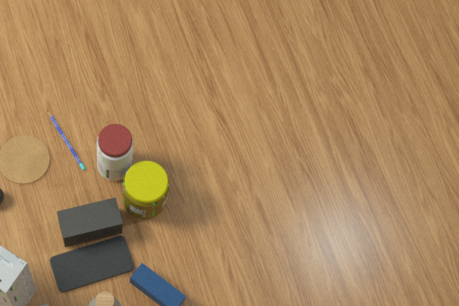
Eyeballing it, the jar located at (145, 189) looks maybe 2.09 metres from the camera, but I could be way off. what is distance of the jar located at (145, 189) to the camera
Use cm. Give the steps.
Actual size ≈ 8.4 cm
Edge pixels: (122, 188), (168, 191)
Apparent size = sqrt((168 - 122)^2 + (191 - 188)^2) = 46 px
Focal length ≈ 930 px
Distance = focal length * actual size / apparent size = 930 * 8.4 / 46 = 169.8 cm
